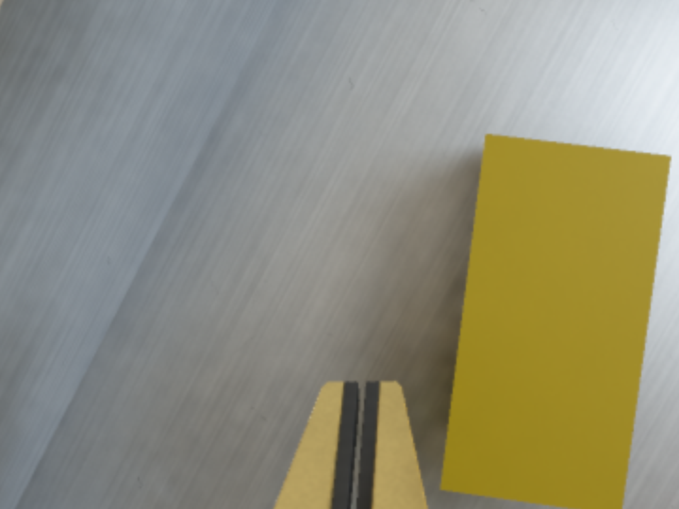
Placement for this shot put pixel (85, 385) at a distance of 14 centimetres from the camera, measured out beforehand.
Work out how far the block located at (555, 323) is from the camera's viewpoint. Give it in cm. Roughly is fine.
10 centimetres
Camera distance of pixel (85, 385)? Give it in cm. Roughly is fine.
14 centimetres
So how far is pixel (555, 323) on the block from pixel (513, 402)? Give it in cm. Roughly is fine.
1 centimetre
